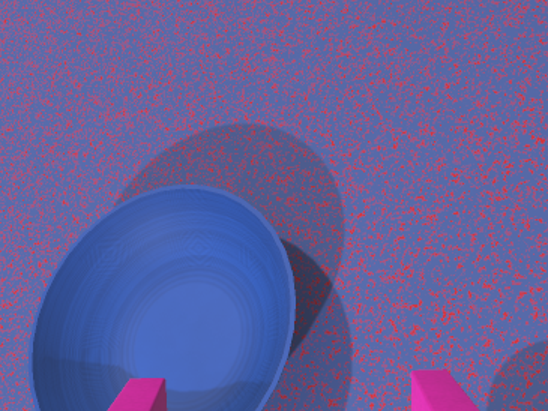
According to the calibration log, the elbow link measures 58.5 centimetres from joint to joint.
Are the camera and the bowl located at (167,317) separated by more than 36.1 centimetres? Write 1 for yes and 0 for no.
1
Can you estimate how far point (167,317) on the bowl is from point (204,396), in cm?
6.2 centimetres
